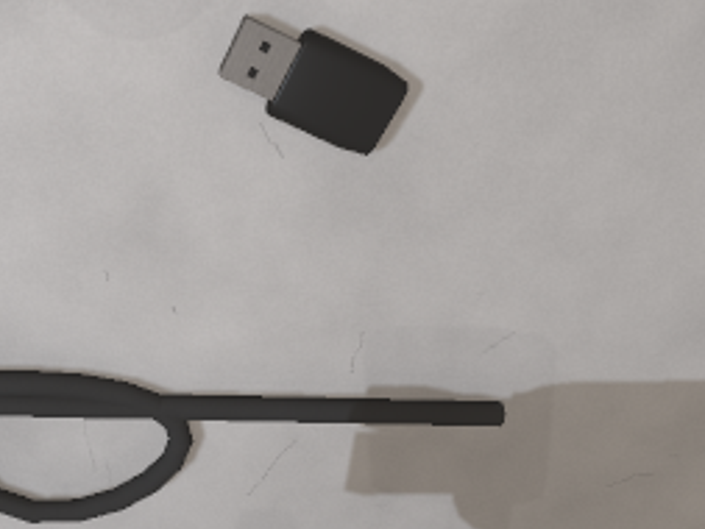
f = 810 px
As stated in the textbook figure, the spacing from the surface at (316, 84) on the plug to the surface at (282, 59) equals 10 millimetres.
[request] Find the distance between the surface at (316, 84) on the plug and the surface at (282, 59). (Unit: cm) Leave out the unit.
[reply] 1
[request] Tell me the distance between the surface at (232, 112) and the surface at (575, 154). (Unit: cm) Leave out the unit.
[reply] 9.1
